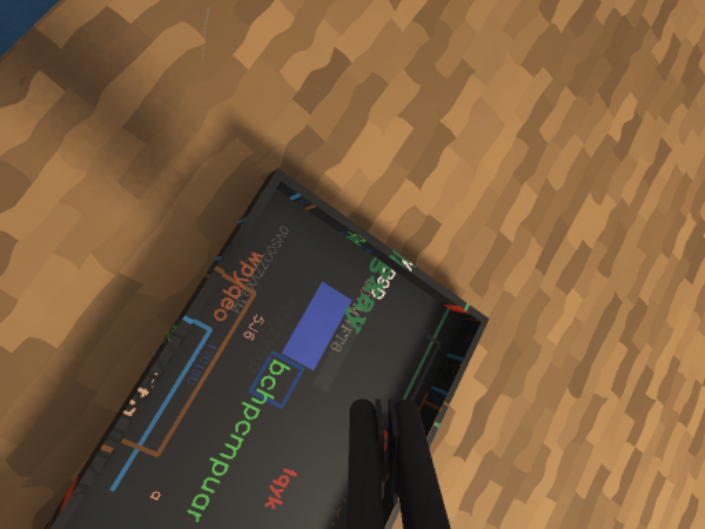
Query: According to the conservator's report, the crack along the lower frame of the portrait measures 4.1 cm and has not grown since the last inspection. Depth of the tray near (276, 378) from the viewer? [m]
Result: 0.191 m
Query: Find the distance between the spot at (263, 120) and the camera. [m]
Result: 0.193 m
